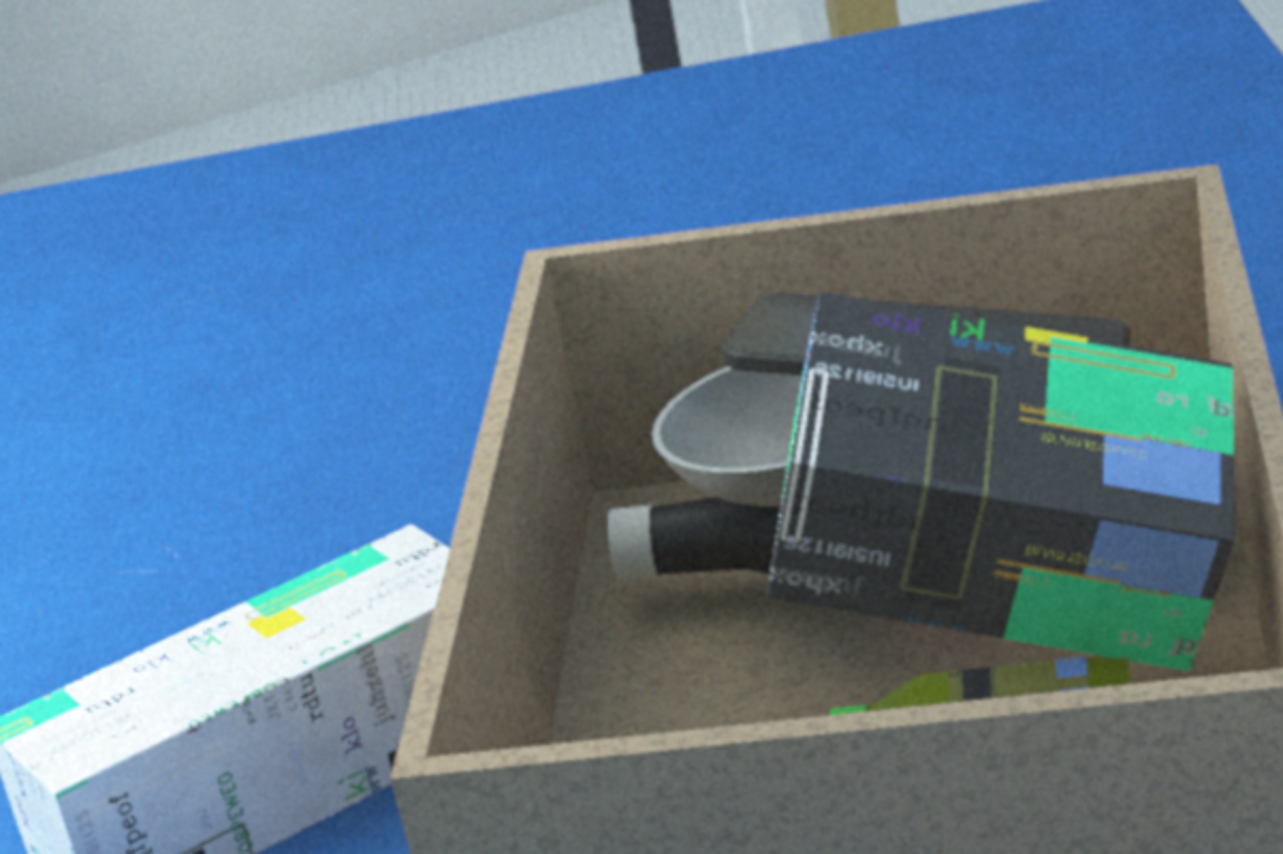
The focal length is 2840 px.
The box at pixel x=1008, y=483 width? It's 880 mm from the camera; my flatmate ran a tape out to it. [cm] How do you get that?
Depth: about 88.0 cm (given)
Edges: (793, 444), (1232, 521)
Size in pixels = sqrt((1232 - 793)^2 + (521 - 444)^2) = 446 px
True size = depth * size in pixels / focal length = 88.0 * 446 / 2840 = 13.8 cm
